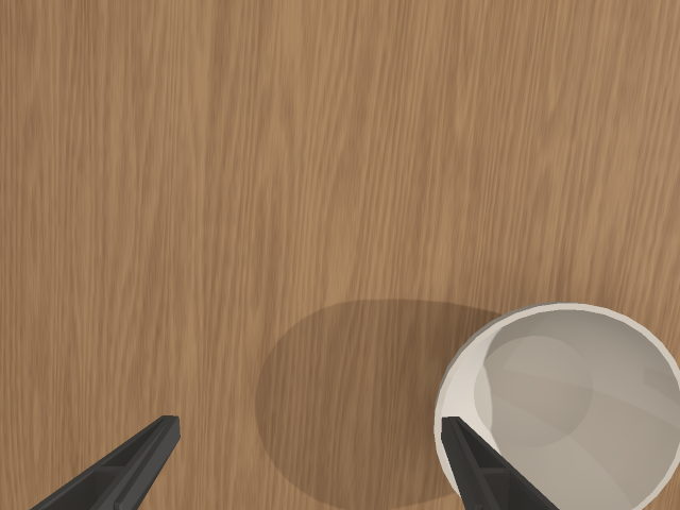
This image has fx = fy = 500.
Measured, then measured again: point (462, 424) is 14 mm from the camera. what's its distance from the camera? I think there's been a mix-up: it looks like 13.5 centimetres, not 14 mm.
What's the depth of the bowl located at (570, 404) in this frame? ~27.1 centimetres
